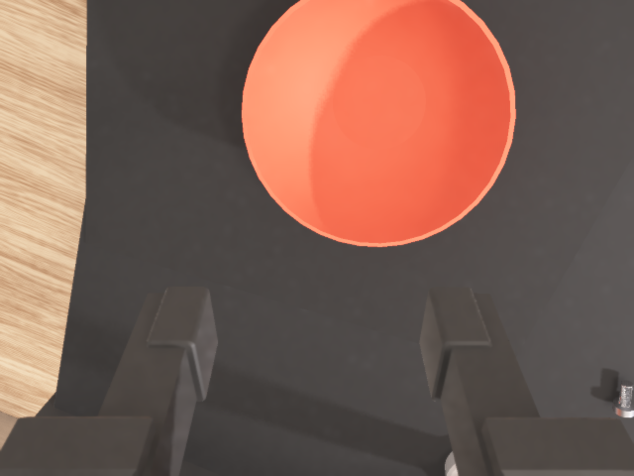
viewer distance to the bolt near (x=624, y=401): 0.471 metres
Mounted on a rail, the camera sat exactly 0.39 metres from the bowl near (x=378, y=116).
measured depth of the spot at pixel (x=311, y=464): 0.599 metres
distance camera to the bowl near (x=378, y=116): 0.39 metres
